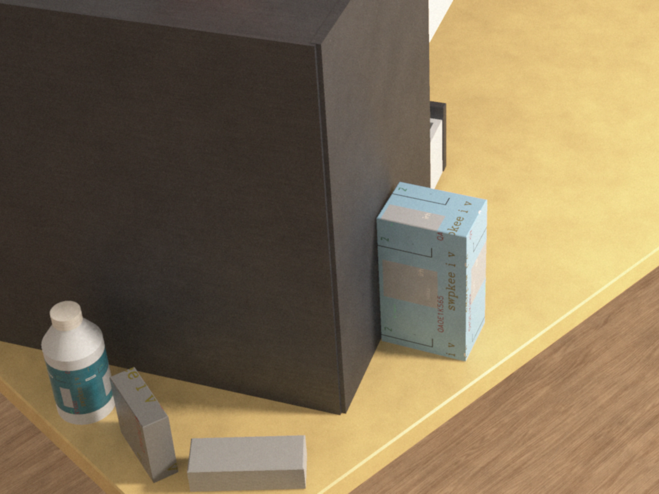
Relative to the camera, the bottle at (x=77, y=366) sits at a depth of 1.39 meters.
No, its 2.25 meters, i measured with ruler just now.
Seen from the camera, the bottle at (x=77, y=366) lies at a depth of 2.25 meters.
